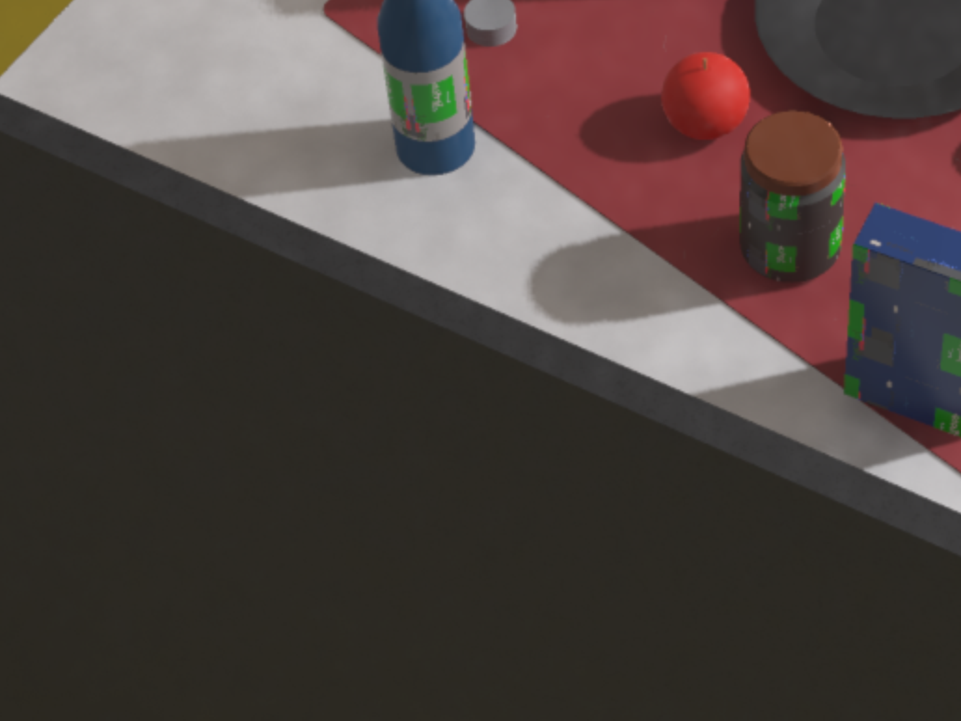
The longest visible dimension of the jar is 0.4 ft.
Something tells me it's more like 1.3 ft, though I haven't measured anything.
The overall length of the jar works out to 0.4 ft.
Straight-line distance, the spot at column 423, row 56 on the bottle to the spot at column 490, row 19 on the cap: 0.6 ft.
